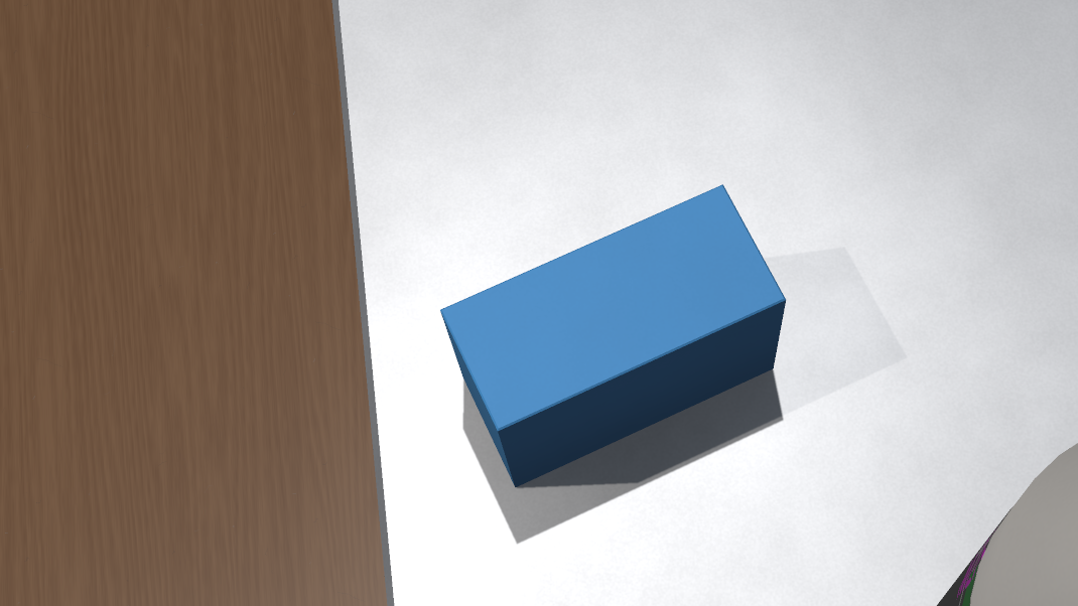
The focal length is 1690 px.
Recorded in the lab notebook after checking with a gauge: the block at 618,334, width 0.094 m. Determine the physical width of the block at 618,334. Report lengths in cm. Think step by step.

Actual size = 9.4 cm (your figure)
Answer: 9.4 cm
